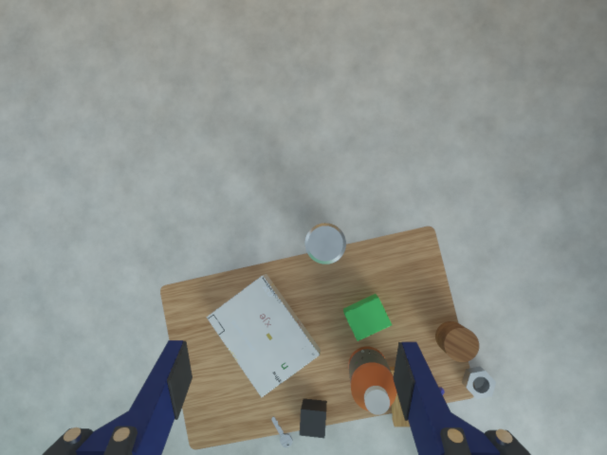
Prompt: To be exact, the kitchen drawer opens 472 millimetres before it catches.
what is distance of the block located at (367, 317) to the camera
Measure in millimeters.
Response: 532

